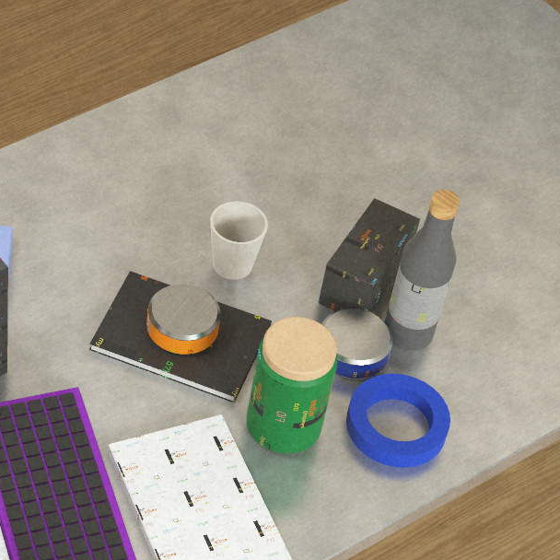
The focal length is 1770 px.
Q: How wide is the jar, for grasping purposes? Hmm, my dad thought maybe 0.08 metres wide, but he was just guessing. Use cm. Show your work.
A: Distance ~ 192.4 cm
Opposite edges: (254, 377), (329, 392)
Size in pixels = sqrt((329 - 254)**2 + (392 - 377)**2) = 76 px
Physical size = distance * size in pixels / focal length = 192.4 * 76 / 1770 = 8.3 cm
